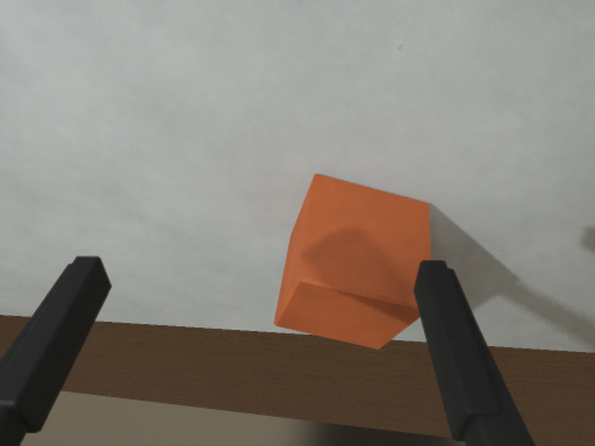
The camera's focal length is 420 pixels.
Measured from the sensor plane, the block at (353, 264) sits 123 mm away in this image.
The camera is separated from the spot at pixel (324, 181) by 138 mm.
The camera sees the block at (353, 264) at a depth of 123 mm.
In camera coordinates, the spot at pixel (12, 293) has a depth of 285 mm.
